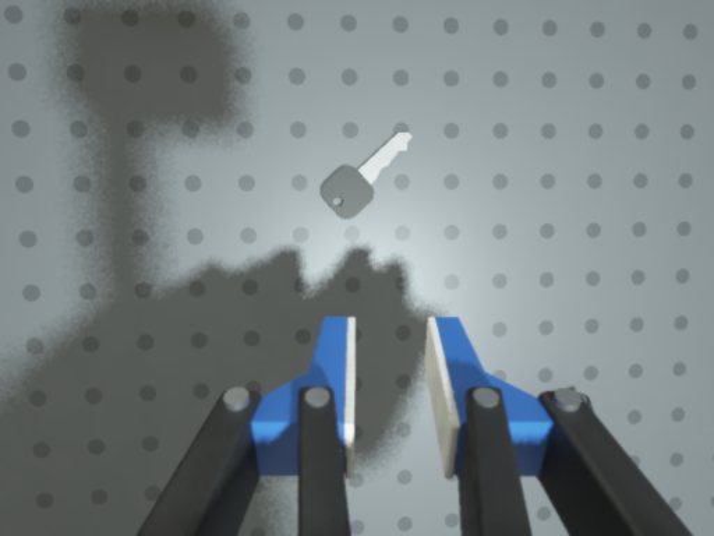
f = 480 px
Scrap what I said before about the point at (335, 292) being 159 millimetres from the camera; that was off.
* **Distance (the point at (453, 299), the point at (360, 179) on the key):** 65 millimetres
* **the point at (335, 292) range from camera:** 204 millimetres
